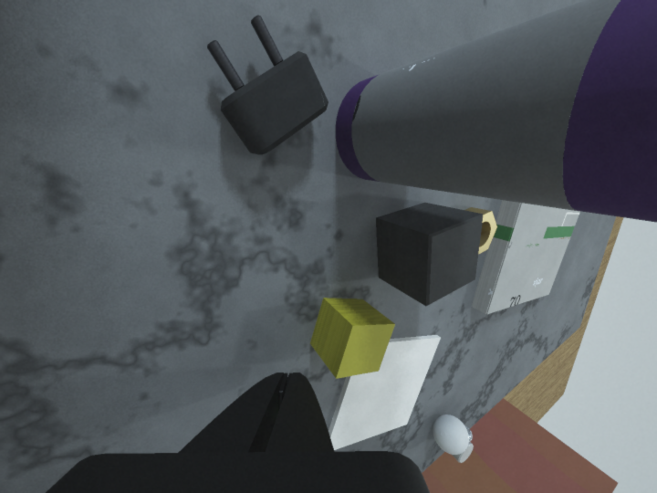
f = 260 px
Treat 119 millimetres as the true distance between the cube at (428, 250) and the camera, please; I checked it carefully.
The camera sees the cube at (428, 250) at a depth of 119 millimetres.
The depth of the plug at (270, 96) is 86 millimetres.
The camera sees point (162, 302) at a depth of 105 millimetres.
